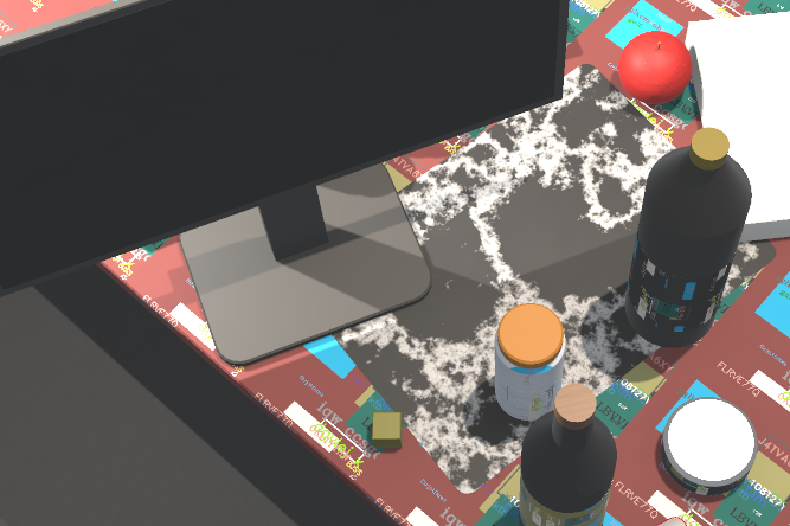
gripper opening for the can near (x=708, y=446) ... 0.09 meters
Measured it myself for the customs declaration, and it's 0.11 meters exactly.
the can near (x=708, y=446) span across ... 0.11 meters
